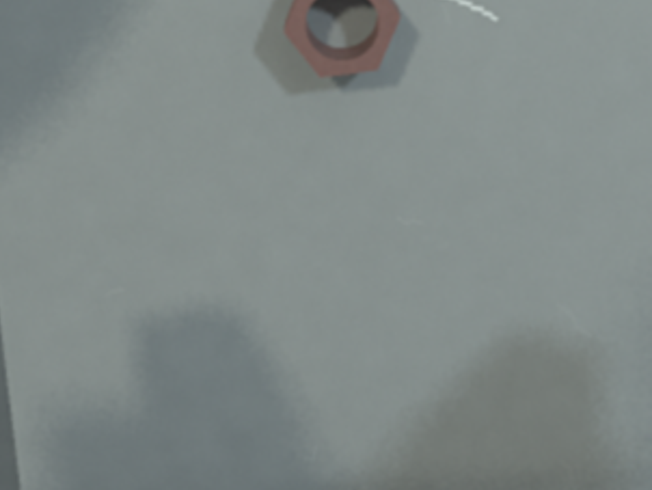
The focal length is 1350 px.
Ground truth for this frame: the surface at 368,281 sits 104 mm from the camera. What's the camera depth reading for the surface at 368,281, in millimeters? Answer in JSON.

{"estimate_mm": 104}

